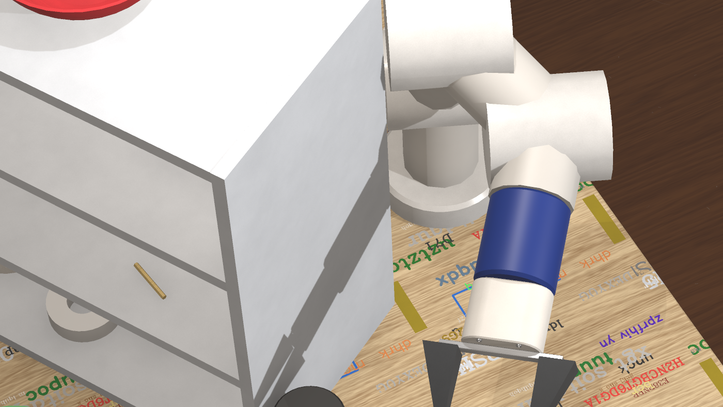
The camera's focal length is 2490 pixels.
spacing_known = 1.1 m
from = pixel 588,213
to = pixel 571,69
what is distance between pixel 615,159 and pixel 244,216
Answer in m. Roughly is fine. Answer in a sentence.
It comes to 1.5 m.
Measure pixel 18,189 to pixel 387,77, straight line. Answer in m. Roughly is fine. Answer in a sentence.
I get 0.3 m.
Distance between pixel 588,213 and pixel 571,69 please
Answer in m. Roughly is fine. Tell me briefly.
Using the given value, 1.1 m.
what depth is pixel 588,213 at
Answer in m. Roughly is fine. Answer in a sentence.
The camera is 2.2 m from pixel 588,213.
